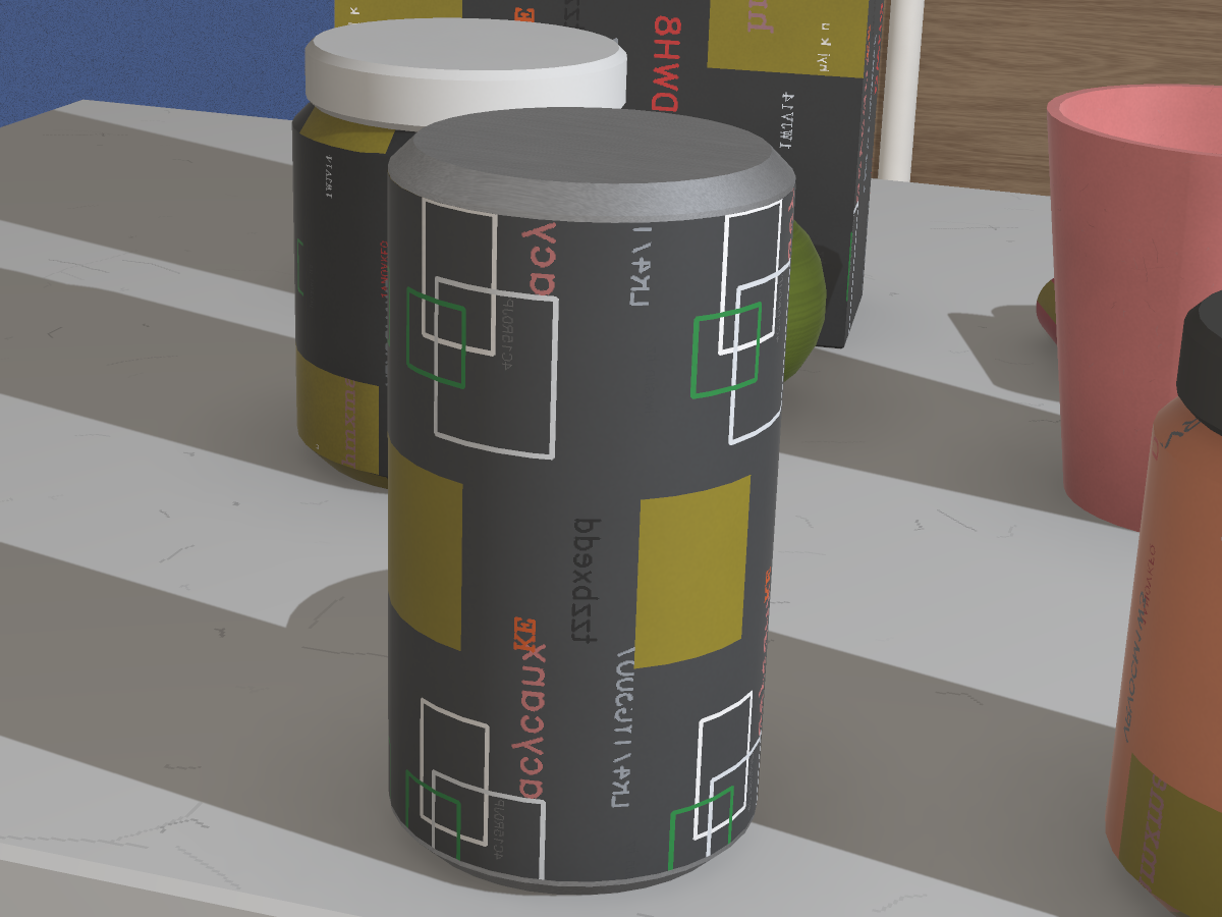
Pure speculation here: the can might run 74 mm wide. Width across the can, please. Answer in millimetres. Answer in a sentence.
The physical width of the can comes out to 64 mm.
